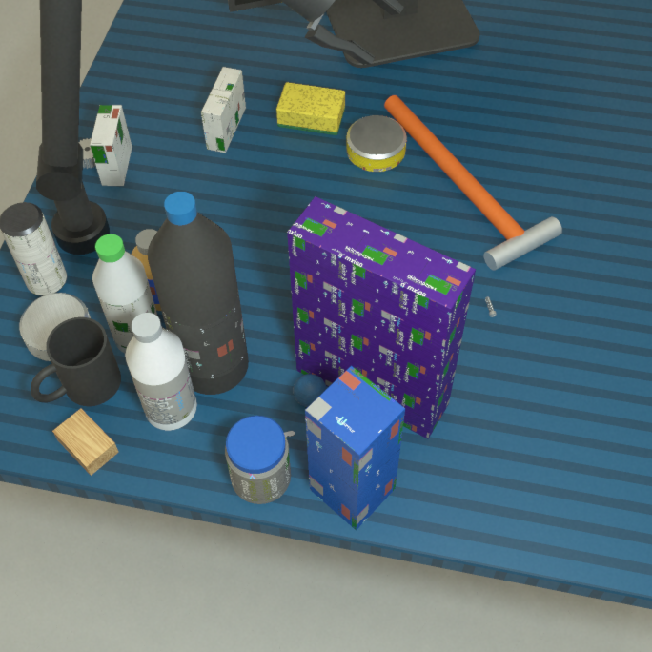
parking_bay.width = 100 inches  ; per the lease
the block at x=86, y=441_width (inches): 1.7
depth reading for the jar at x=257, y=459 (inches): 40
